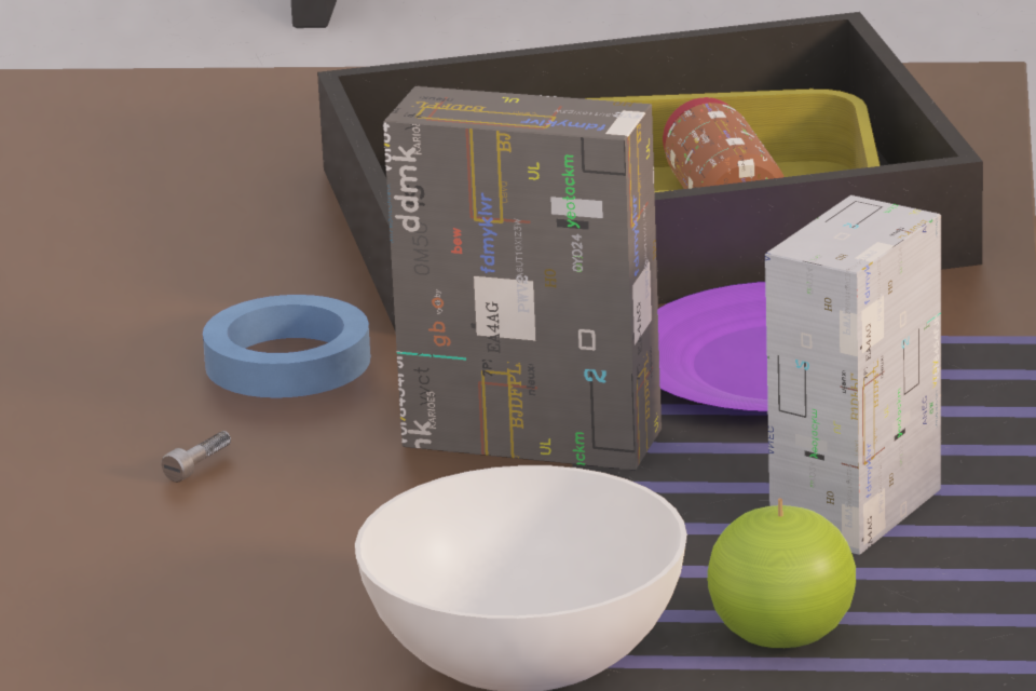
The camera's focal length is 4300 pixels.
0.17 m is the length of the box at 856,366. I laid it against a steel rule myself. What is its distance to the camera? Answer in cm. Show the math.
True size = 17.0 cm (your figure)
Opposite edges: (853, 195), (853, 553)
Size in pixels = 553 - 195 = 358 px
Distance = focal length * true size / size in pixels = 4300 * 17.0 / 358 = 204.2 cm
